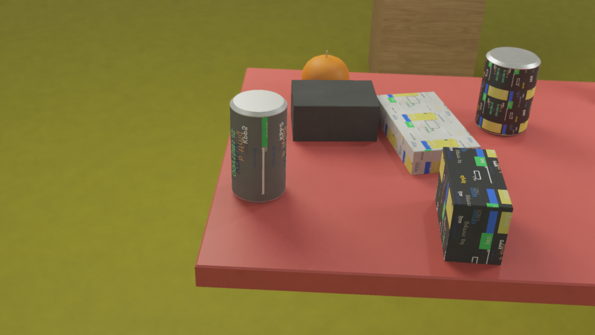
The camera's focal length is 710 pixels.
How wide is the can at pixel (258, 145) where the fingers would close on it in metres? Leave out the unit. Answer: 0.064
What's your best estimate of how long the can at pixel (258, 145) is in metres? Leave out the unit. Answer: 0.134
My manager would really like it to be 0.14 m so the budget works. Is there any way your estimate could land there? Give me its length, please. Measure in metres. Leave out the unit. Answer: 0.134
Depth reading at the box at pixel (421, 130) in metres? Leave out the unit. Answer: 0.95
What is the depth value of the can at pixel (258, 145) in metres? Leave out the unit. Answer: 0.807
